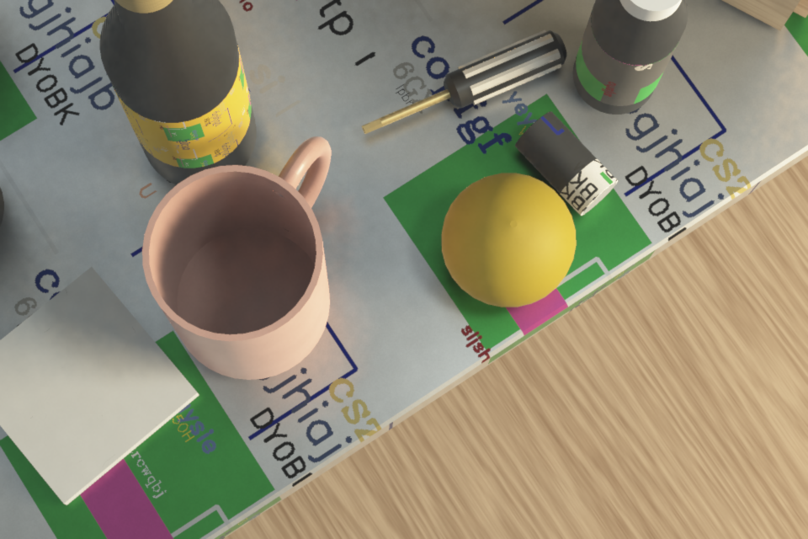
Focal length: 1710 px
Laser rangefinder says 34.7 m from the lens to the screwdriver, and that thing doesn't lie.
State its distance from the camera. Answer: 34.7 m can't be right. It looks like about 34.7 inches.
